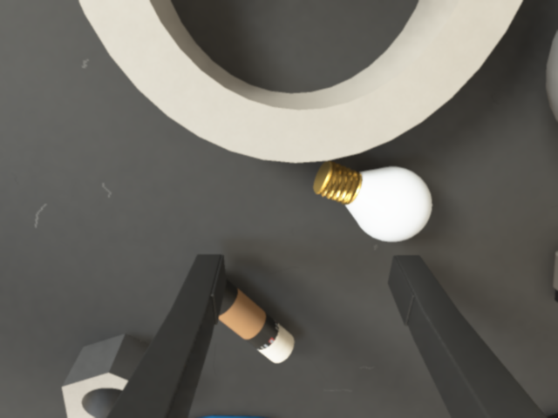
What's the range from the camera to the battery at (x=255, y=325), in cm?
14.1
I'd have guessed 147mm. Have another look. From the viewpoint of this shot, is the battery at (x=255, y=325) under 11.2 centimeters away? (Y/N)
N
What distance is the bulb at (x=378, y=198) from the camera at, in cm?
10.6
